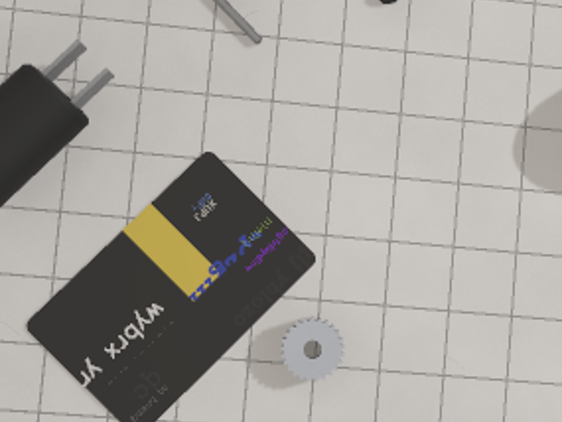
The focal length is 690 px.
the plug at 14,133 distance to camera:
8.7 inches
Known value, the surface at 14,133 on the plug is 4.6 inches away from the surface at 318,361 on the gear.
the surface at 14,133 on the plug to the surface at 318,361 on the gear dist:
4.6 inches
